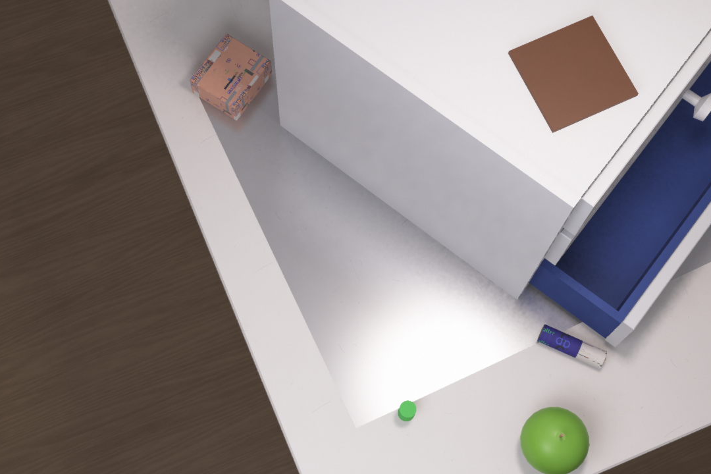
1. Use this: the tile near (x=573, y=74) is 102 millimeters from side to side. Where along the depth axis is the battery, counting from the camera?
approx. 1538 millimeters
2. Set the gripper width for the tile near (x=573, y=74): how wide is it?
102 millimeters
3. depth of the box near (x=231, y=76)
approx. 1633 millimeters
